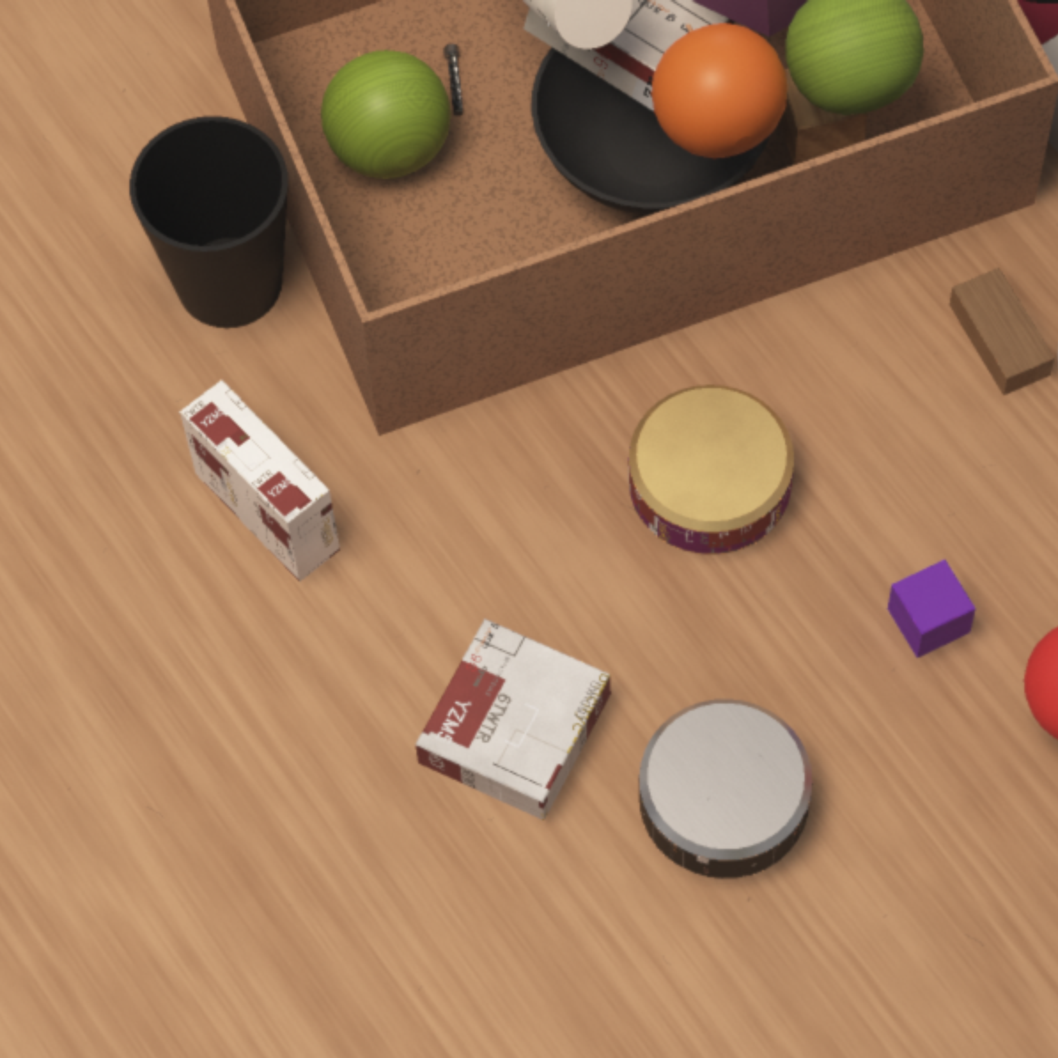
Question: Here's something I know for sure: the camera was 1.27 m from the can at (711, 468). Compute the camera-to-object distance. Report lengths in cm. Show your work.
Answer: Distance = 127.0 cm (your figure)
There's nothing to calculate: the depth is 127.0 cm.
